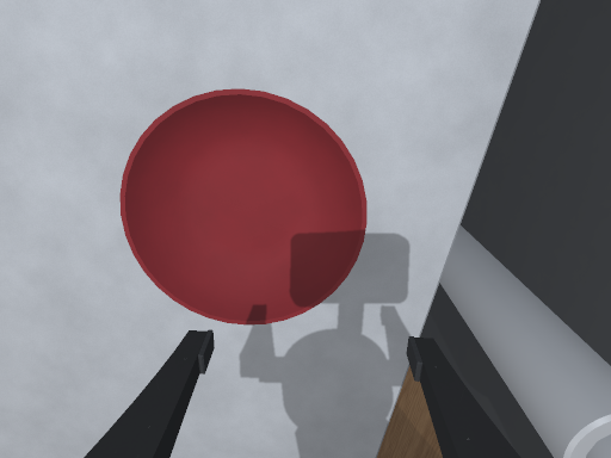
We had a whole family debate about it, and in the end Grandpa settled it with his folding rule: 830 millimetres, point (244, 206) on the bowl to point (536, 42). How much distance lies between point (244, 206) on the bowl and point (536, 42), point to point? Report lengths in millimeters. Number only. 830
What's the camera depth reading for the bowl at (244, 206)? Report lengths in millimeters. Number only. 245
